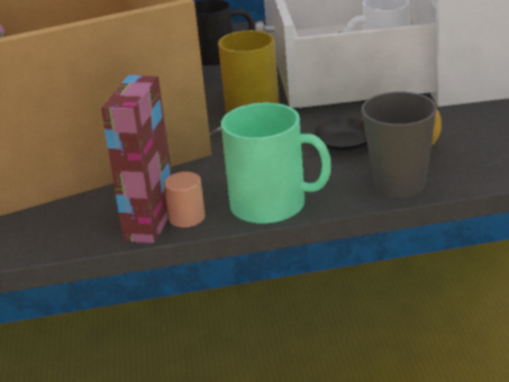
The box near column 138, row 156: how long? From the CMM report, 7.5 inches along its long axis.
7.5 inches.

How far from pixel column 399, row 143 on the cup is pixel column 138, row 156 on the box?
About 11.8 inches.

